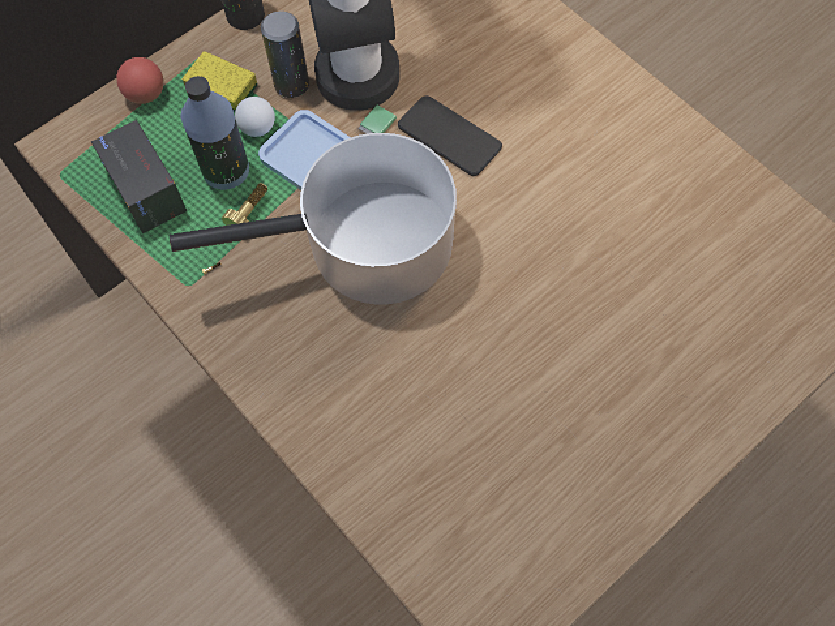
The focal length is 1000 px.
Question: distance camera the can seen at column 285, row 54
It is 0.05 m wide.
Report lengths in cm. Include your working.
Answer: True span = 5.0 cm, as given
Endpoints: (268, 58), (302, 51)
Span in pixels = √((302 − 268)² + (58 − 51)²) = 35 px
Depth = focal length × true span ÷ span in pixels = 1000 × 5.0 ÷ 35 = 142.9 cm
